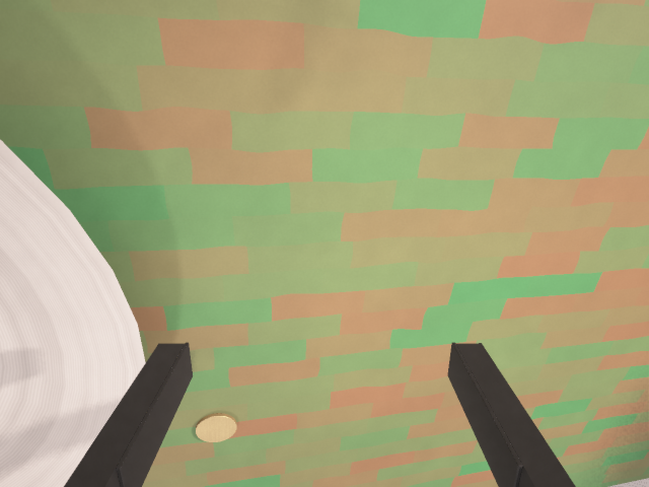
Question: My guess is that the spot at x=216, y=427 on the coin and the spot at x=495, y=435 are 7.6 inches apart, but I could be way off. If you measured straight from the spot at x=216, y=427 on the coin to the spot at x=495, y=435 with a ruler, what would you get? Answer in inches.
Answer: 6.5 inches

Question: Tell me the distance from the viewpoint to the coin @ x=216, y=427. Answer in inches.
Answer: 8.2 inches

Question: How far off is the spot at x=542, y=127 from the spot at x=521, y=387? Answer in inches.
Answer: 6.5 inches

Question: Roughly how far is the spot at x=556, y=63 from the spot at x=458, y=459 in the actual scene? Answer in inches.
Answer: 9.9 inches

